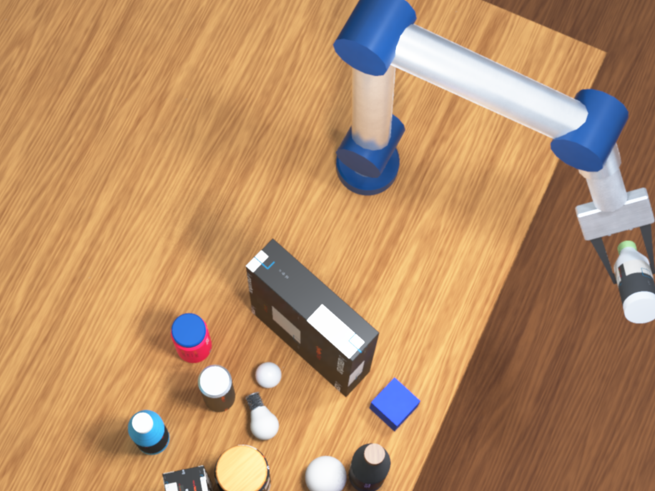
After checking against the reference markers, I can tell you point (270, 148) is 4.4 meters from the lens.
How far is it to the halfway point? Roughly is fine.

2.2 meters

